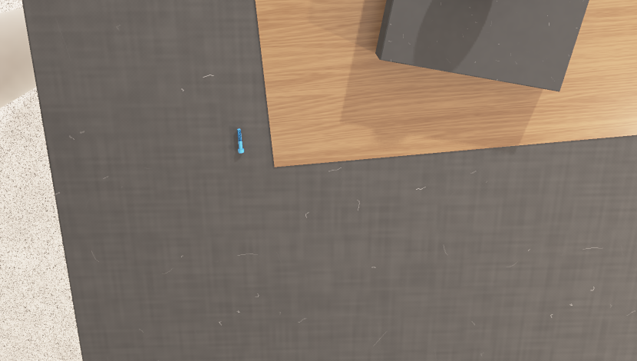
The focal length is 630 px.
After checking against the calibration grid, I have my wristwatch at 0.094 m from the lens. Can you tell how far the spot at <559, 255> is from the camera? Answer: Roughly 0.544 m.
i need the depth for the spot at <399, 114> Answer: Approximately 0.493 m.
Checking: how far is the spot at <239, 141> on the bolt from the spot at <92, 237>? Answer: 0.152 m
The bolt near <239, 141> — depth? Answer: Roughly 0.494 m from the viewpoint.
